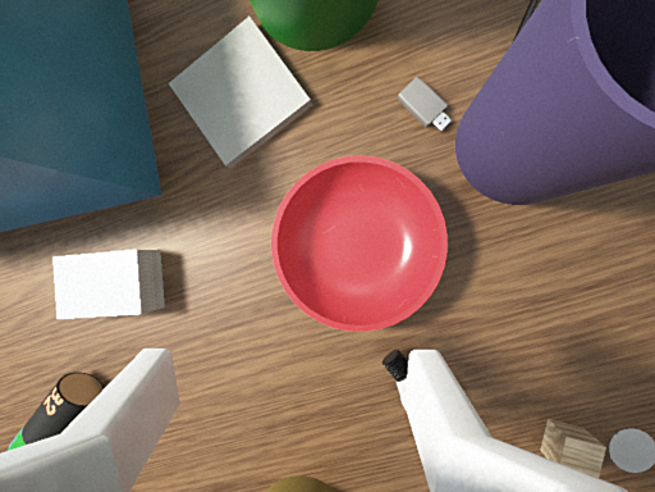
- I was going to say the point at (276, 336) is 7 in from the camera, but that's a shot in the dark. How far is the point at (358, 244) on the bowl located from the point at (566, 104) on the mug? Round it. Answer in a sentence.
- It's about 4 in.
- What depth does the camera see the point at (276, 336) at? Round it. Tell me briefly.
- About 8 in from the camera.
